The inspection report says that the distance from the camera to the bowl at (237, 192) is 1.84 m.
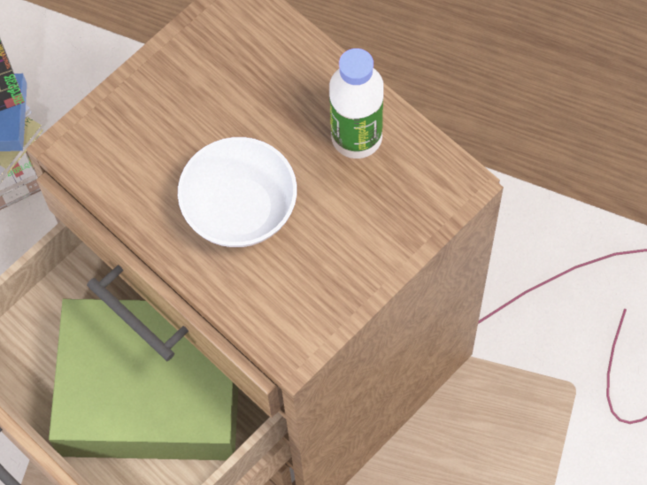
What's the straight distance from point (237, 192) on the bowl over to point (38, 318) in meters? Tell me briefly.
Straight line: 0.34 m.
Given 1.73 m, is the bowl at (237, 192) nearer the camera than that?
No
